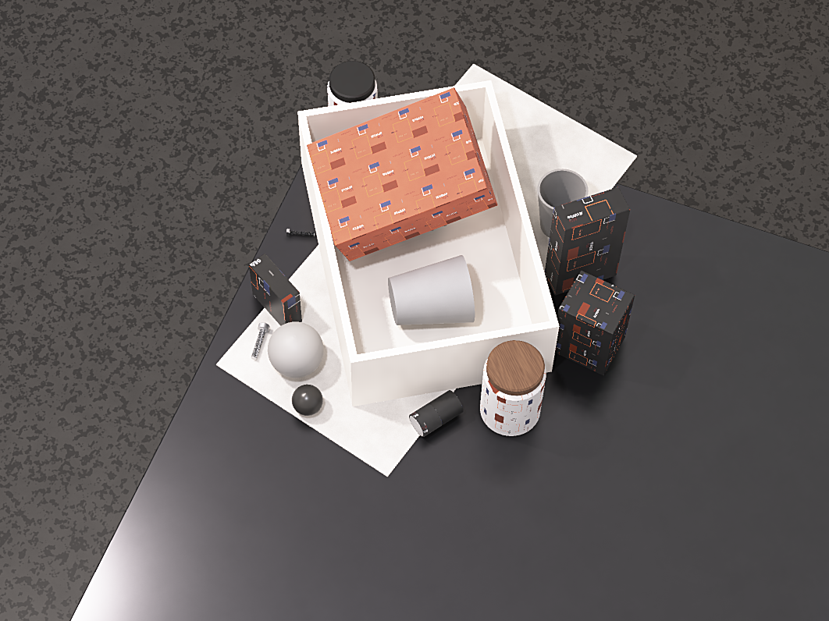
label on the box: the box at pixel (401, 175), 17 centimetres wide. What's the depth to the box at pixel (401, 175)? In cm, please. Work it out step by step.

Physical size ≈ 17.0 cm, as given
Opposite edges: (323, 203), (478, 145)
Apparent size = √((478 - 323)² + (203 - 145)²) = 165 px
Focal length ≈ 1840 px
Distance = focal length × physical size / apparent size = 1840 × 17.0 / 165 = 189.6 cm
